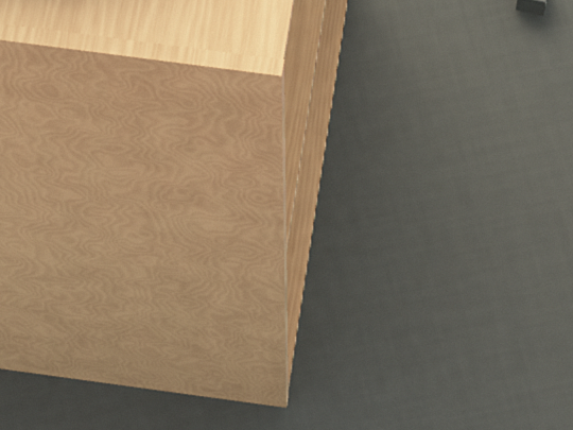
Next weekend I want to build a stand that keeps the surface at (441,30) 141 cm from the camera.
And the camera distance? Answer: 166 cm
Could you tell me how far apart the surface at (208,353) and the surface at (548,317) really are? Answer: 24 cm
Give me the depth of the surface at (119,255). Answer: 135 cm
